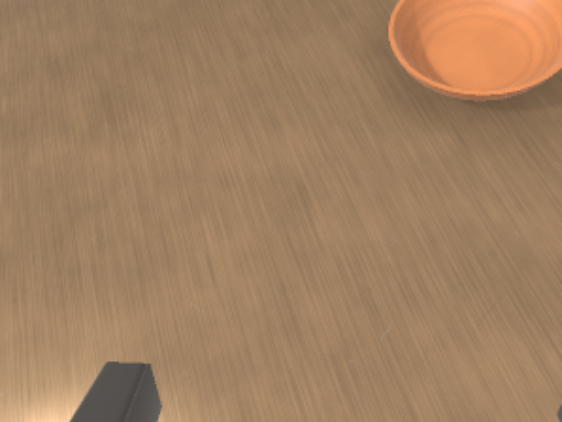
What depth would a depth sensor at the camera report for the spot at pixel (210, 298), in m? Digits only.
0.283
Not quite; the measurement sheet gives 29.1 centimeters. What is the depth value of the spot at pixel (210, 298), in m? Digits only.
0.291
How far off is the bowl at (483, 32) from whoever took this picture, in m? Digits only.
0.349
